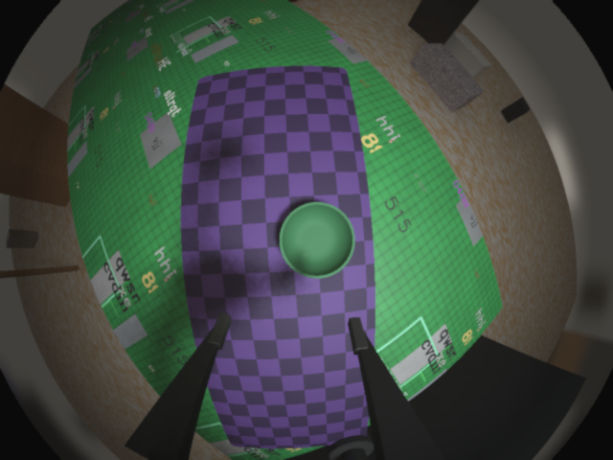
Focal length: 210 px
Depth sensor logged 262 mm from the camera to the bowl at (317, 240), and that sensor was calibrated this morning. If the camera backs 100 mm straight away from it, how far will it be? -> That comes to 362 mm.
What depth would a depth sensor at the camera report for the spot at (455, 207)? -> The spot at (455, 207) is at a depth of 286 mm.
